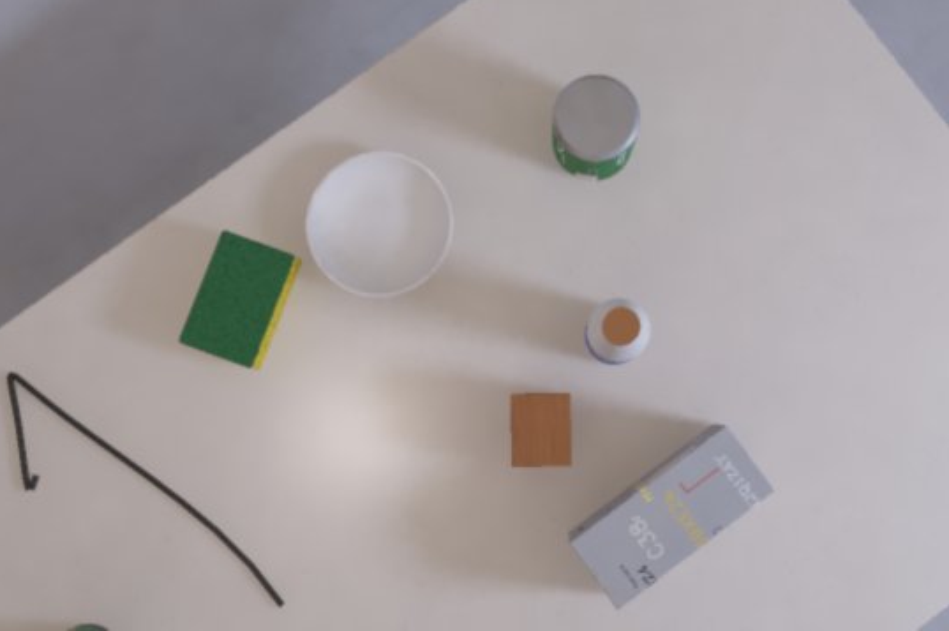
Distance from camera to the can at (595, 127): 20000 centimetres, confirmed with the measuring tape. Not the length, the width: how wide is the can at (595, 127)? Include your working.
20000 centimetres can't be right, so I'll go by the picture.
Depth ~ 111.5 cm
Edge pixels: (552, 127), (637, 127)
Span in the image = 637 - 552 = 85 px
Focal length ~ 1340 px
True span = depth * span in the image / focal length = 111.5 * 85 / 1340 = 7.1 cm
